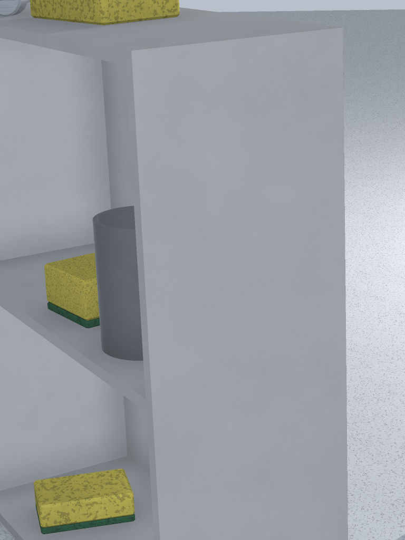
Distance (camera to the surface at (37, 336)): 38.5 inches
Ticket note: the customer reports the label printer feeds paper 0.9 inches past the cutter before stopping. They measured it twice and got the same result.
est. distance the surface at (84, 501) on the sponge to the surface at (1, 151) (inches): 10.4
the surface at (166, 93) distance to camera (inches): 24.8
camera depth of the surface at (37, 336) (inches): 38.5
